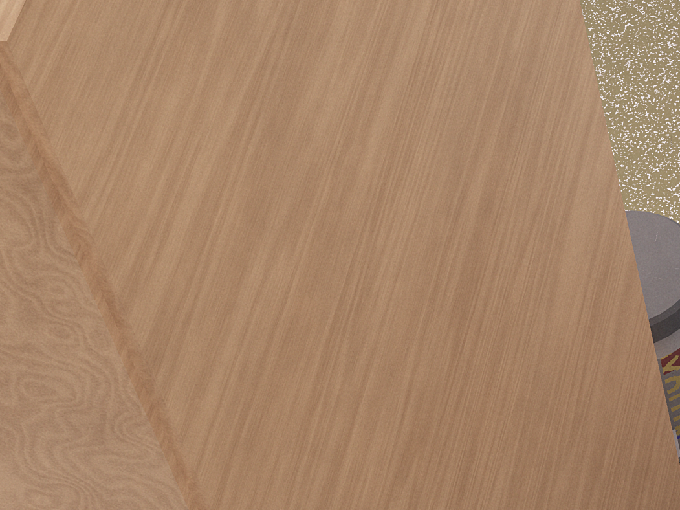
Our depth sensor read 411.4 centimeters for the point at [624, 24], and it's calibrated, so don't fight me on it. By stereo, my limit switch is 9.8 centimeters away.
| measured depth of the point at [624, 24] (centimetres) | 411.4 |
